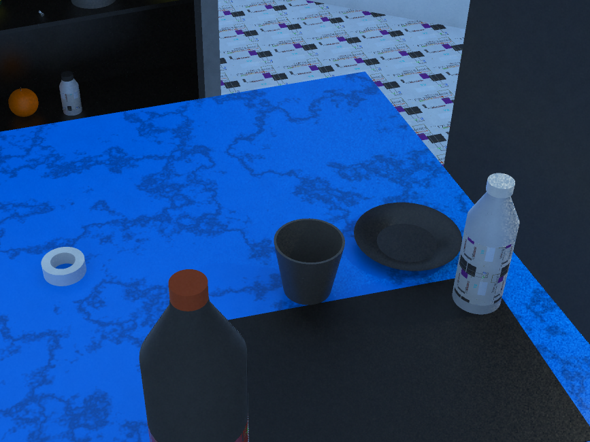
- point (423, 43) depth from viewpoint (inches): 126
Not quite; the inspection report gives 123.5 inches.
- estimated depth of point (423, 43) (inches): 123.5
